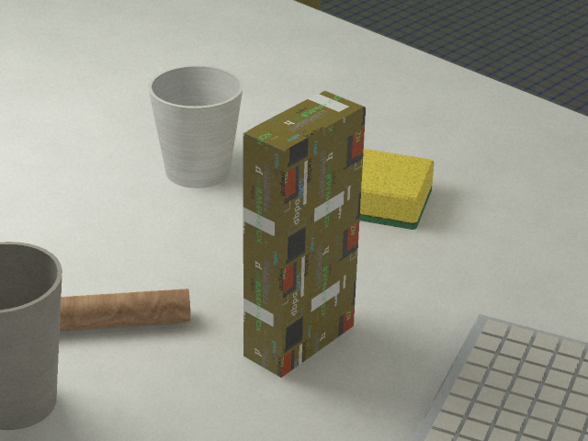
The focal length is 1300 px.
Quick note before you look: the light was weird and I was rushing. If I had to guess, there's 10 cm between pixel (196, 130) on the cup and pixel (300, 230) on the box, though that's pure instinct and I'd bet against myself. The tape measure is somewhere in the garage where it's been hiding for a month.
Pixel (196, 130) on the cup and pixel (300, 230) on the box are 26 cm apart.
